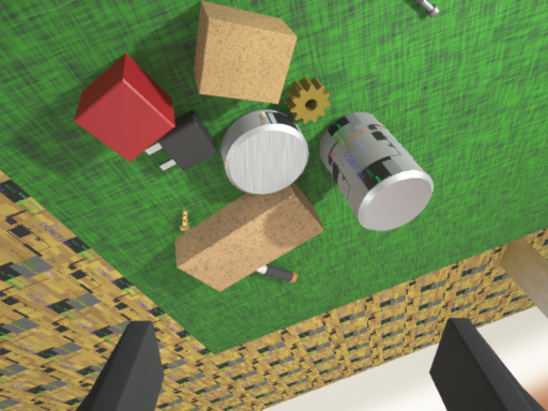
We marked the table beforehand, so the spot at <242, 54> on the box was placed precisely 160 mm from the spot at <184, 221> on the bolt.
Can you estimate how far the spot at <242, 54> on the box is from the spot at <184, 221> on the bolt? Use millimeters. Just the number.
160
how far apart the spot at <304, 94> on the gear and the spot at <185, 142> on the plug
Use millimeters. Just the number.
88
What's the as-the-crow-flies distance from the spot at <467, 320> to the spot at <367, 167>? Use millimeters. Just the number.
168
